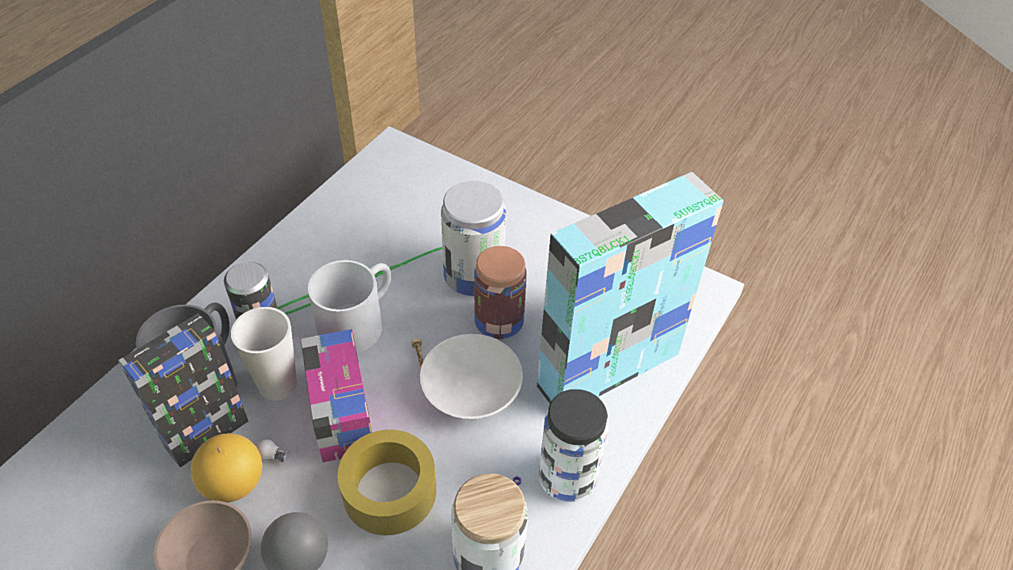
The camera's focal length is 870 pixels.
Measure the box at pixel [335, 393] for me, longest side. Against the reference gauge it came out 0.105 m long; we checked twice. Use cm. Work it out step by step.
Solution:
True size ~ 10.5 cm, as given
Answer: 10.5 cm
